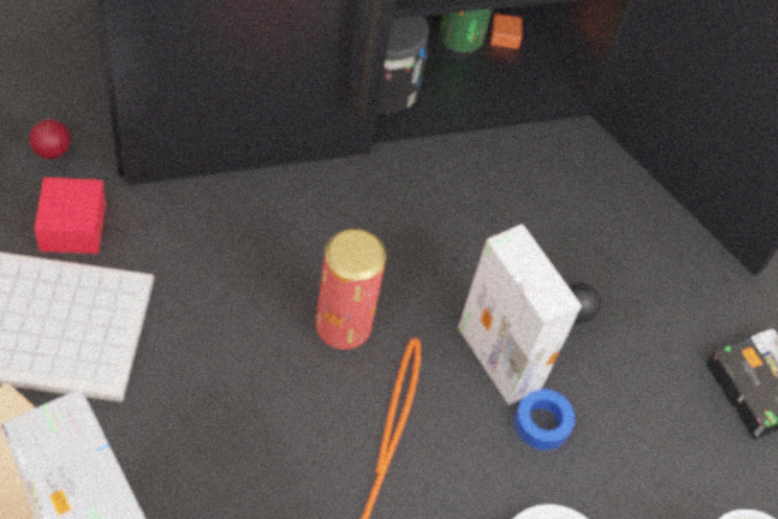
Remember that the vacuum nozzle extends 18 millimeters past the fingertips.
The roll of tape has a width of 50 millimeters.
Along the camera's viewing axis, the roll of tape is 1116 millimeters out.
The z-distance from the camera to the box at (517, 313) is 1036 millimeters.
